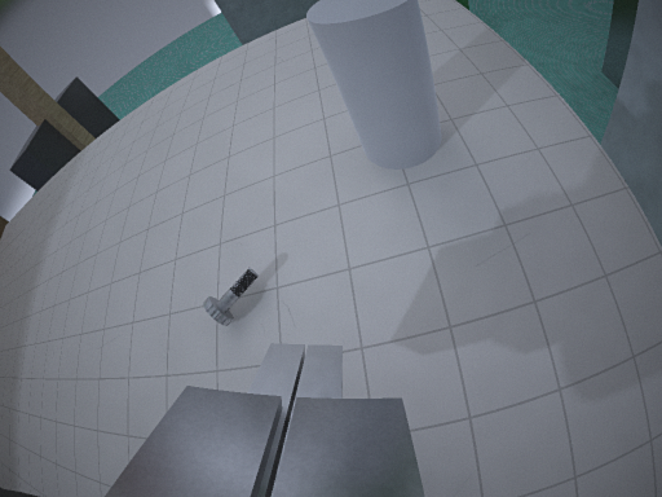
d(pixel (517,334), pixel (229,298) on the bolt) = 4.4 in.
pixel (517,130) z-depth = 5.1 in.
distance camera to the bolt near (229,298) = 5.1 in.
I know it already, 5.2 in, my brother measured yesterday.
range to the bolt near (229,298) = 5.2 in.
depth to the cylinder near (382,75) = 3.9 in.
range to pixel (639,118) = 12.9 in.
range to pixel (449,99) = 6.1 in.
